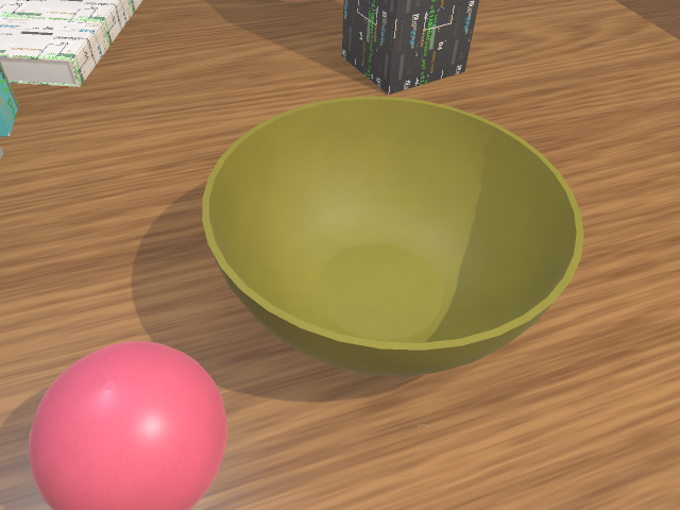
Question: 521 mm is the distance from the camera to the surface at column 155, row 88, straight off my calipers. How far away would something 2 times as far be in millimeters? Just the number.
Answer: 1042

